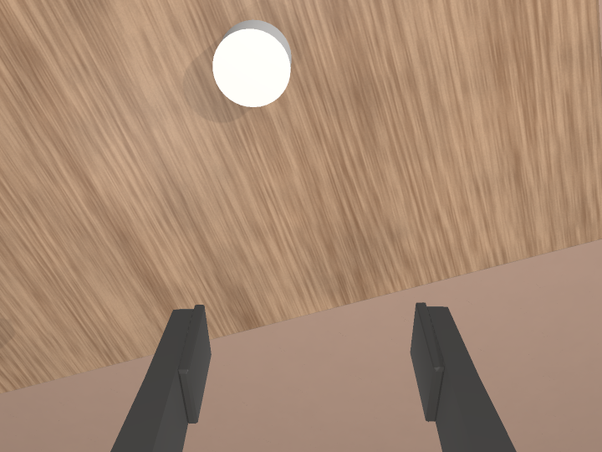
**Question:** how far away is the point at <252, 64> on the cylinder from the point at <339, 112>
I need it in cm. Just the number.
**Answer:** 5.9

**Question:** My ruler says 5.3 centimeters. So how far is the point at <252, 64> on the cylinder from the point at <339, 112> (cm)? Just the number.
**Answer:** 5.3

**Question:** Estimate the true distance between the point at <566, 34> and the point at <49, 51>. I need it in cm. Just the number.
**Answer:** 23.9

